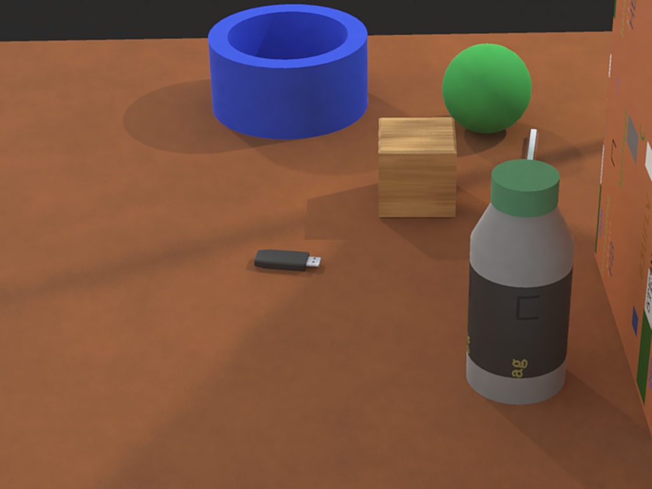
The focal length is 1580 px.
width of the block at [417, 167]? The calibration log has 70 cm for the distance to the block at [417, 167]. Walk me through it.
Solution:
Depth = 70.0 cm (your figure)
Edges: (378, 168), (456, 168)
Size in the image = 456 - 378 = 78 px
Actual size = depth × size in the image / focal length = 70.0 × 78 / 1580 = 3.5 cm
